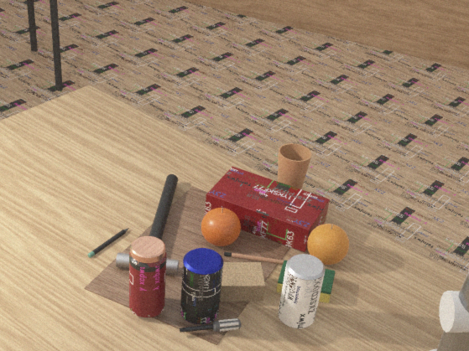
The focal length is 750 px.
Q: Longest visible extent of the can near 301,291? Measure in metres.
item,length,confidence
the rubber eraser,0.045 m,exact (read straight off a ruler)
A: Approximately 0.13 m.
